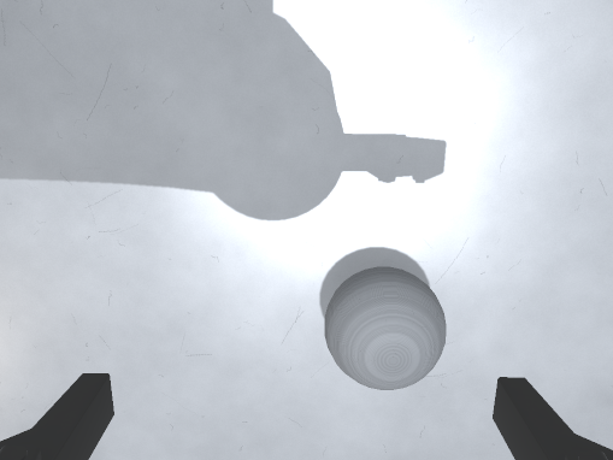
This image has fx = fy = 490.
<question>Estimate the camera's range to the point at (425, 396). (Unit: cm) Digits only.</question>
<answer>33</answer>
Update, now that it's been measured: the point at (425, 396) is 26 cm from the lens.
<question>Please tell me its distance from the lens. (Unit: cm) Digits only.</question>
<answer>26</answer>
